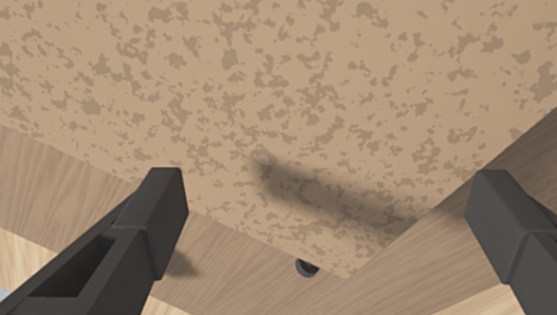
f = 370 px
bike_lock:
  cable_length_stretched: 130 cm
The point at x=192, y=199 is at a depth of 12 cm.
